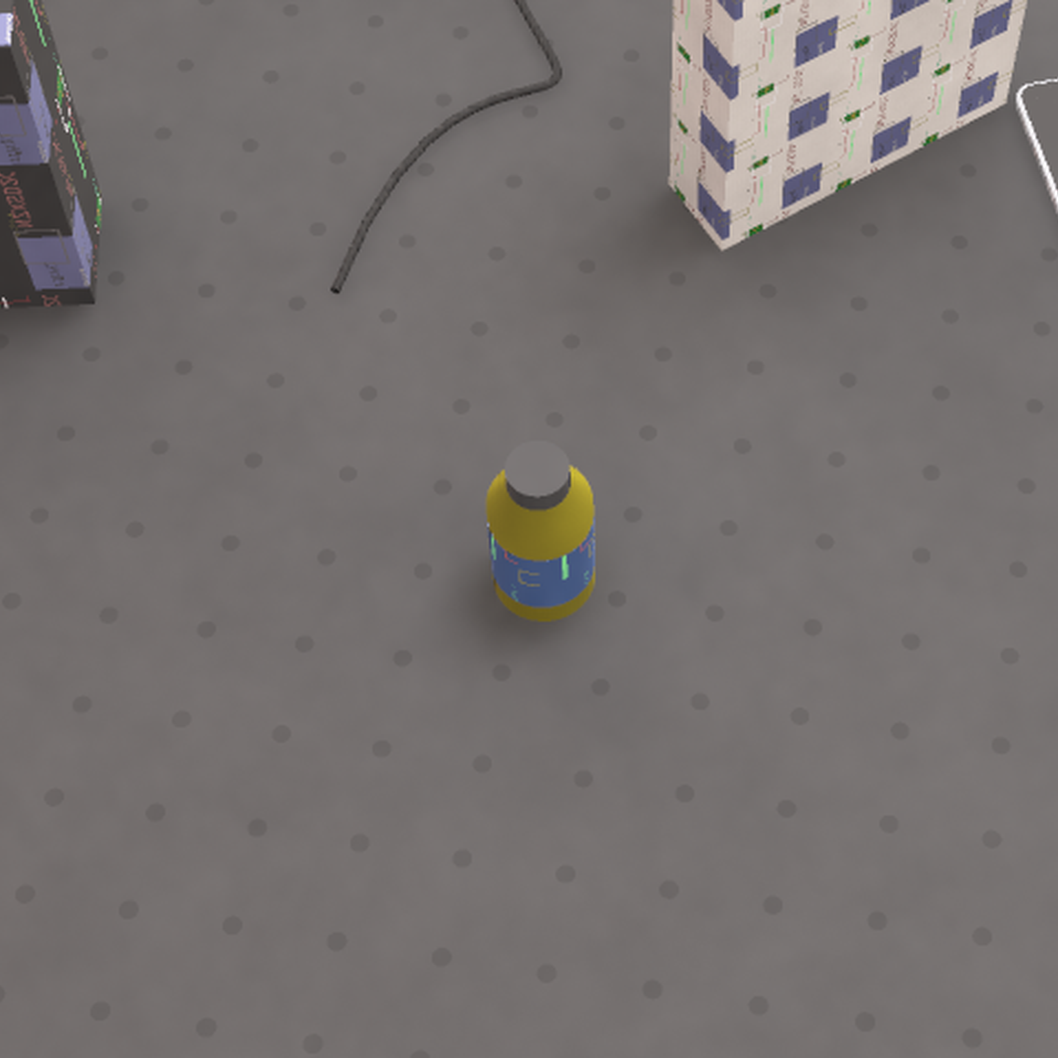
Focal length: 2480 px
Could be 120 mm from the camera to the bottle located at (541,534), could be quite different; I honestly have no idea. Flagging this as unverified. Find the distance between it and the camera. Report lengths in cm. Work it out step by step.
Actual size ~ 4.8 cm
Edge pixels: (490, 535), (593, 526)
Size in pixels = sqrt((593 - 490)**2 + (535 - 526)**2) = 103 px
Distance from the camera = focal length * actual size / size in pixels = 2480 * 4.8 / 103 = 115.6 cm
